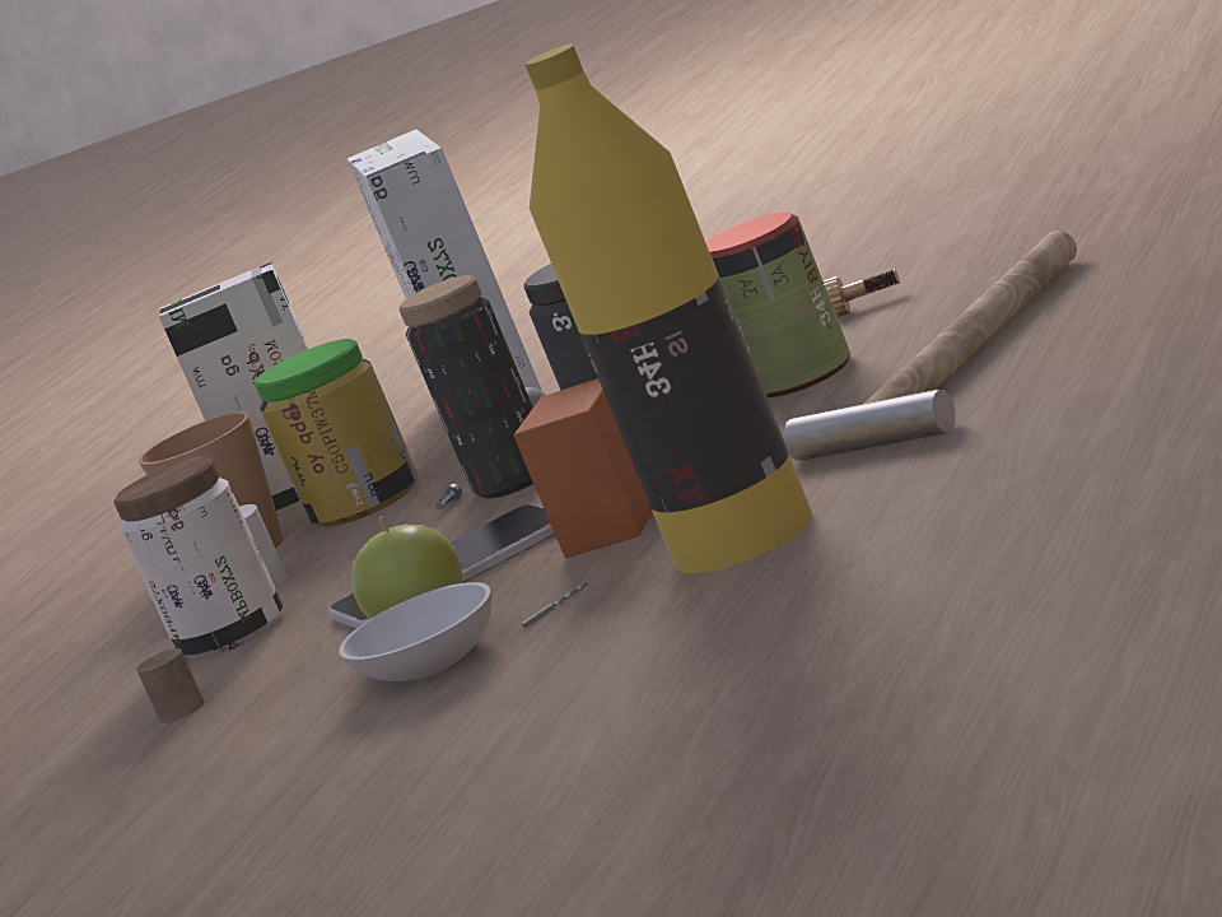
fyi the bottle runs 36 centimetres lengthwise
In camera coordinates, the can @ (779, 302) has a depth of 239 centimetres.
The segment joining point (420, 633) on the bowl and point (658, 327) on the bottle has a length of 29 centimetres.
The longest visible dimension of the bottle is 36 centimetres.
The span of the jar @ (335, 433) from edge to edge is 10 centimetres.
